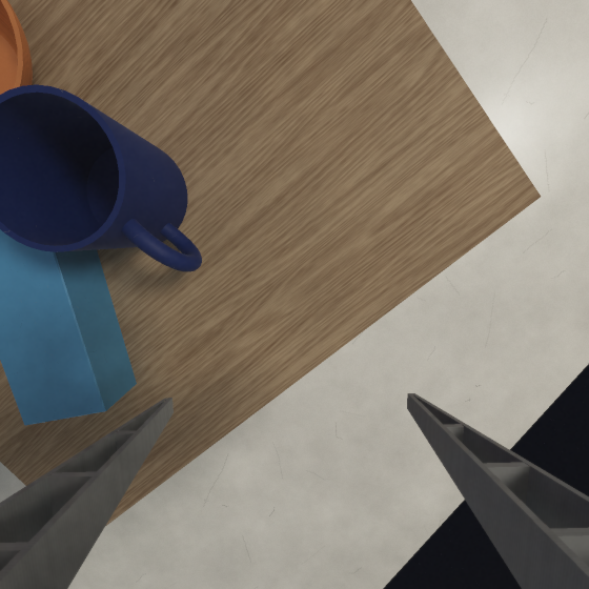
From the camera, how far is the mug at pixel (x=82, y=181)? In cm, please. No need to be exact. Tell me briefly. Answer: Somewhere near 22cm.
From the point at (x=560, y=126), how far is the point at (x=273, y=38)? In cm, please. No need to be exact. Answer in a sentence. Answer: I'd say 20cm.
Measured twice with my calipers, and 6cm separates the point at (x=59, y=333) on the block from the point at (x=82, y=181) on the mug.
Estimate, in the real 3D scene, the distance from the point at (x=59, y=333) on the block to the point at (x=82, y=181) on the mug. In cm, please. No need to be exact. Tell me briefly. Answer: 6cm
